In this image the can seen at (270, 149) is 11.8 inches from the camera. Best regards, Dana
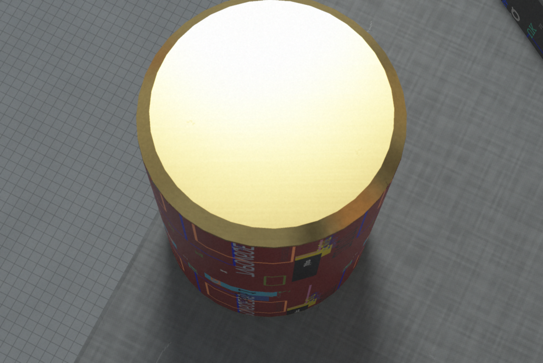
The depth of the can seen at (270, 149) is 11.8 inches.
